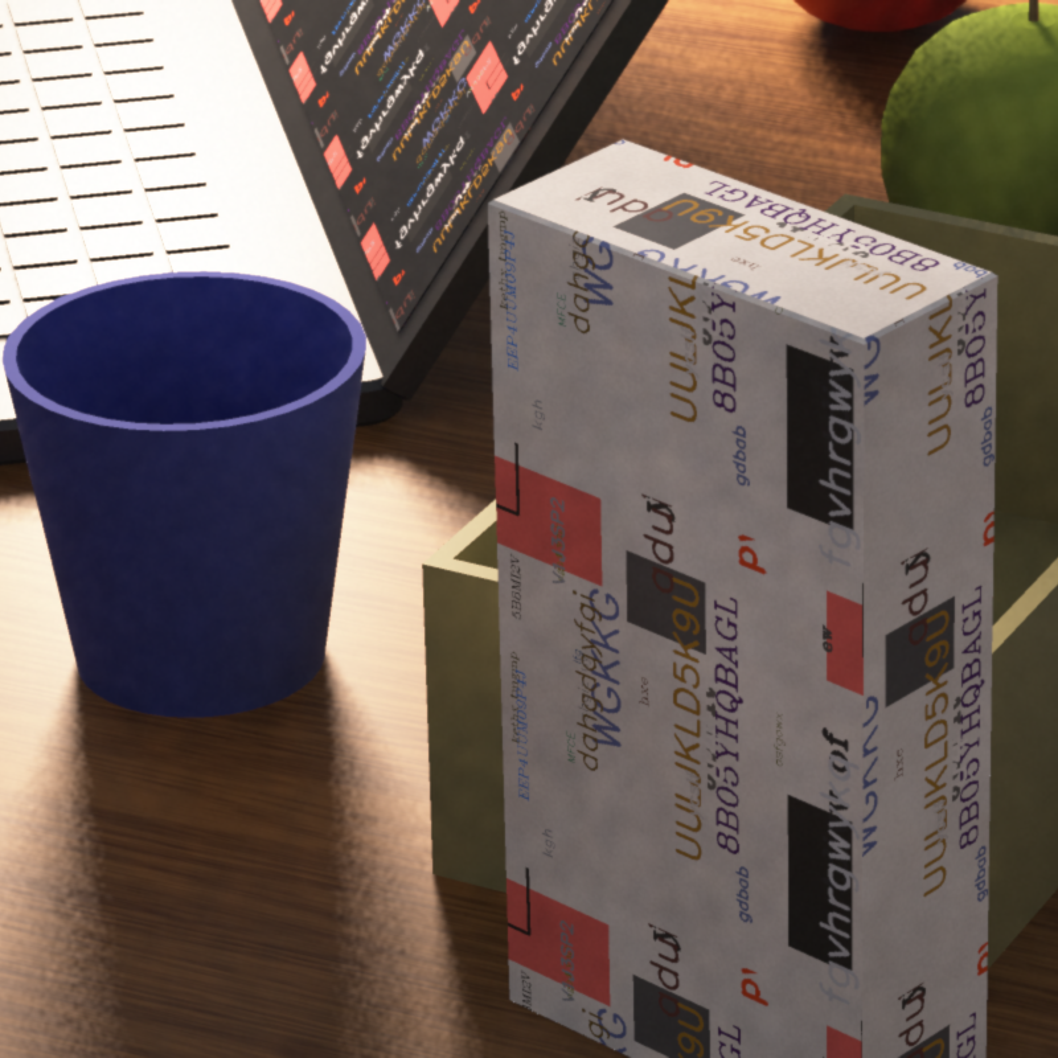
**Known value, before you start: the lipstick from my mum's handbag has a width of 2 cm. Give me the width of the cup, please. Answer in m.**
Around 0.068 meters

